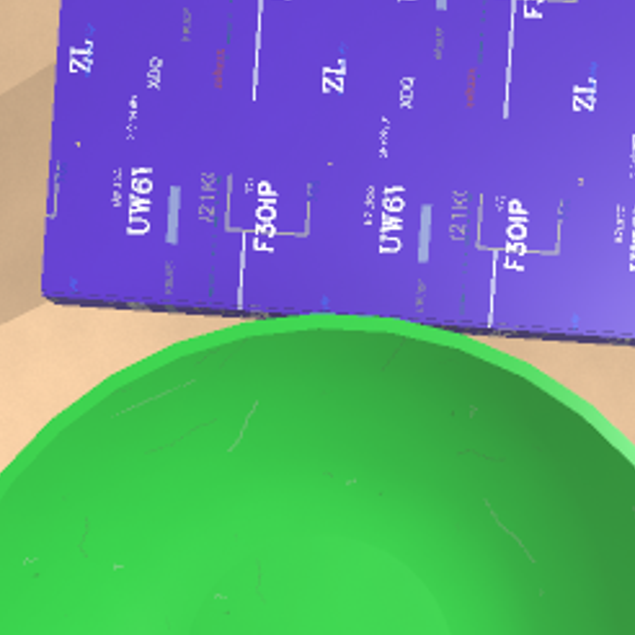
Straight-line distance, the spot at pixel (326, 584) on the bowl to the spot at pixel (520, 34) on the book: 14.5 centimeters.
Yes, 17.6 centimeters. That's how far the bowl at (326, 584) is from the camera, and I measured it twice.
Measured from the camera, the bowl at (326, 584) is 17.6 centimeters away.
